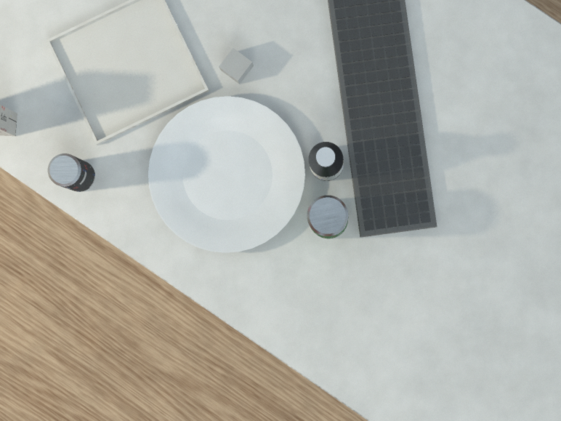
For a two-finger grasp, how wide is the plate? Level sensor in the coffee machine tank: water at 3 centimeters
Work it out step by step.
Distance from the camera ≈ 228.7 cm
Opposite edges: (171, 229), (281, 119)
Size in the image = √((281 − 171)² + (229 − 119)²) = 156 px
Focal length ≈ 1370 px
True size = distance from the camera × size in the image ÷ focal length = 228.7 × 156 ÷ 1370 = 26.0 cm
